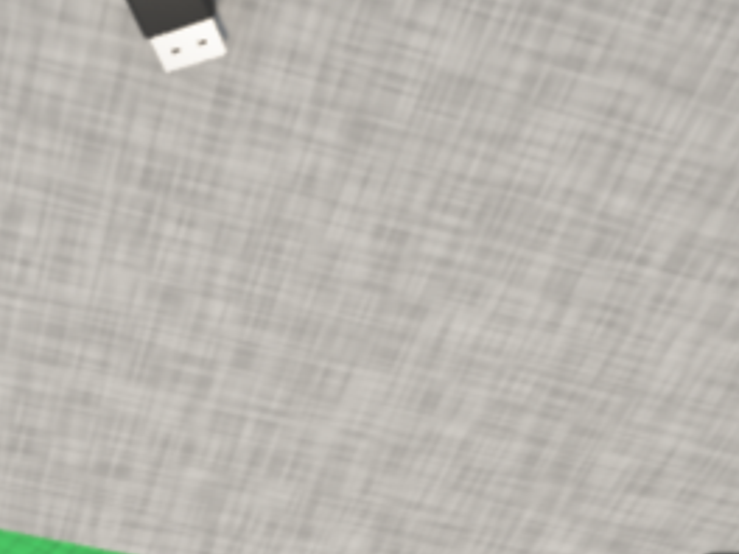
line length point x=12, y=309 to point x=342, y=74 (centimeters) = 11
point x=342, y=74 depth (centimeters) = 26
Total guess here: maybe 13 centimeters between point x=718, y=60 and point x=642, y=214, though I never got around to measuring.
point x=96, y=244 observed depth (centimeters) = 29
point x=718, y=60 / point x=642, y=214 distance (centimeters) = 4
